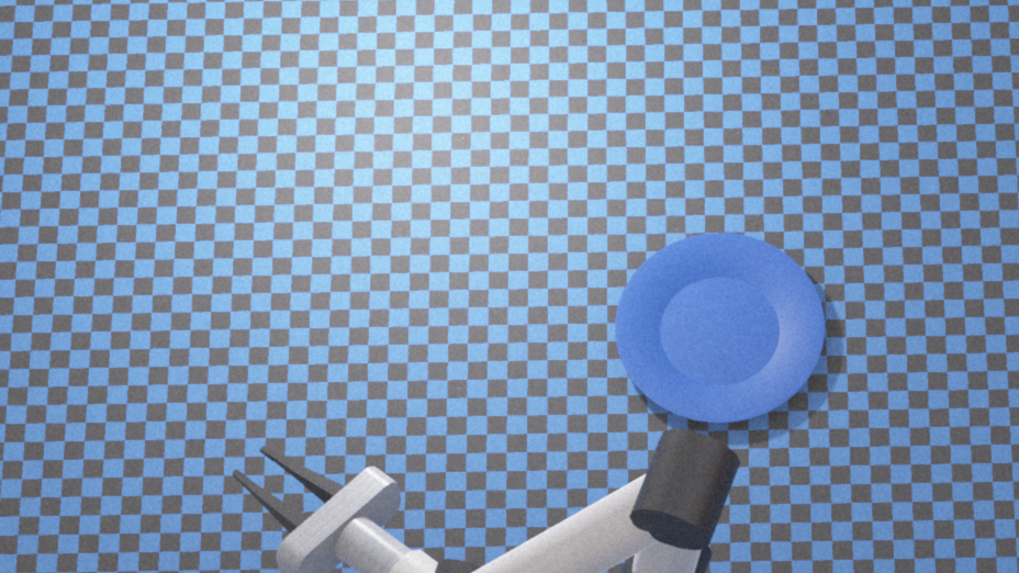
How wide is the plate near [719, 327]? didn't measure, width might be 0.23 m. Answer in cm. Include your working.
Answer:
Depth: about 379.9 cm
Opposite edges: (615, 327), (824, 327)
Size in the image = 824 - 615 = 209 px
Focal length: about 3860 px
Physical size = depth * size in the image / focal length = 379.9 * 209 / 3860 = 20.6 cm
